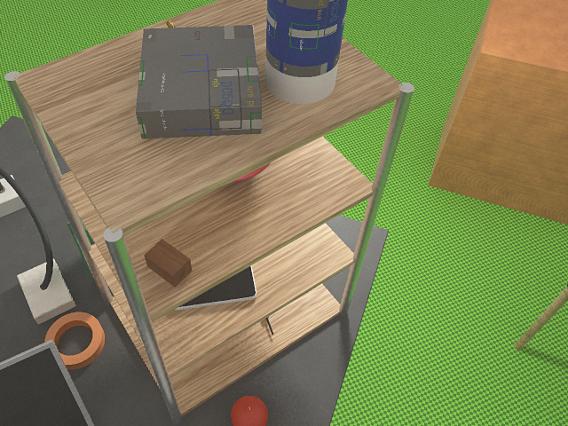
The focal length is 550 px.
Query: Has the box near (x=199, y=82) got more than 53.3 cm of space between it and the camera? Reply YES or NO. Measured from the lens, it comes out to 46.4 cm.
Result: NO
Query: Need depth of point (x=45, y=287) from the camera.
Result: 84.4 cm
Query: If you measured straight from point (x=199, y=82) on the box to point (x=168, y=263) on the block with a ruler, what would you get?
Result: 18 cm
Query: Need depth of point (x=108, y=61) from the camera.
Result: 52.7 cm
